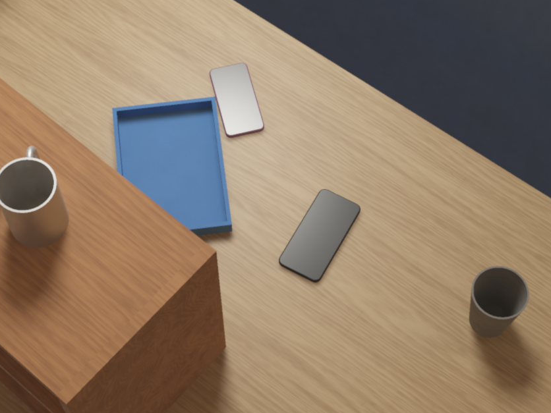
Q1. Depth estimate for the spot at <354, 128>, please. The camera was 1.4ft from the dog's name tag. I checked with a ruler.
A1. Approx. 6.8ft

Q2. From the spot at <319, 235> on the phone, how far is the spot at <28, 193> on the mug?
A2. Approx. 1.8ft

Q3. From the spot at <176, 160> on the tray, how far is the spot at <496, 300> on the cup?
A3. Approx. 1.9ft

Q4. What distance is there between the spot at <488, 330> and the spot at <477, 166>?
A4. Approx. 1ft

